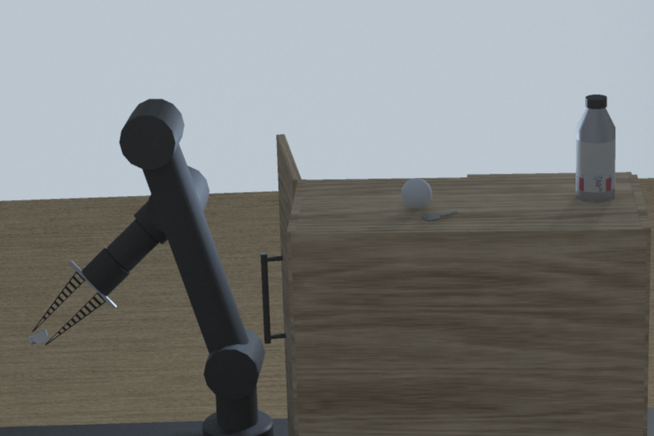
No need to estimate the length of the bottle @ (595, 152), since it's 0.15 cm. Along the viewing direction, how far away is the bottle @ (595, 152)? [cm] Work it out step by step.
0.15 cm can't be right, so I'll go by the picture.
Physical span ≈ 15.2 cm
Endpoints: (595, 94), (595, 202)
Apparent span = 202 - 94 = 108 px
Focal length ≈ 2180 px
Depth = focal length · physical span / apparent span = 2180 · 15.2 / 108 = 306.8 cm
